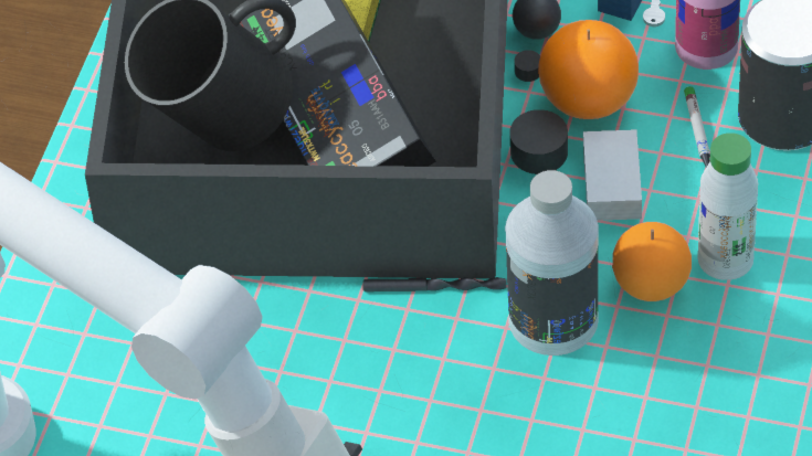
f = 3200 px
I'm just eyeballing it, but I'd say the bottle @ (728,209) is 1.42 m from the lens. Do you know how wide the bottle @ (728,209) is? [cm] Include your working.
Depth ≈ 237.6 cm
Opposite edges: (699, 205), (755, 207)
Size in the image = √((755 - 699)² + (207 - 205)²) = 56 px
Physical size = depth · size in the image / focal length = 237.6 · 56 / 3200 = 4.2 cm
